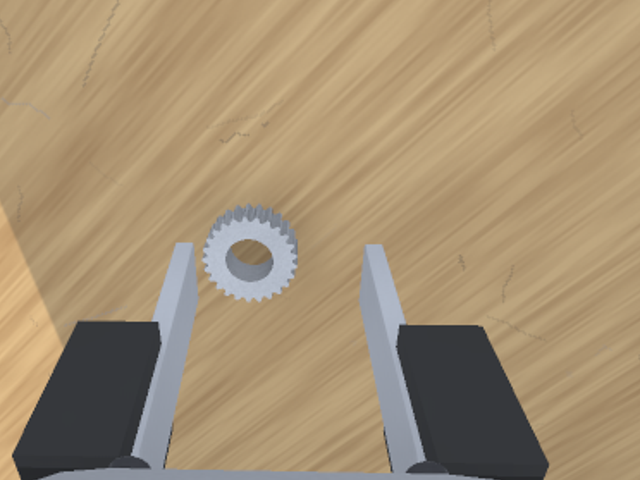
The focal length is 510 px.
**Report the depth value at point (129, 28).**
4.7 in

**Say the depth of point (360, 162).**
5.4 in

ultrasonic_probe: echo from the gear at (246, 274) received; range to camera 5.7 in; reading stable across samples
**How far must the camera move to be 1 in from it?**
4.7 in

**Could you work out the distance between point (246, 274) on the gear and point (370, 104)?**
2.3 in

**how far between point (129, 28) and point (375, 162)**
2.9 in

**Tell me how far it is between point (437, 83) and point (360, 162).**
1.1 in

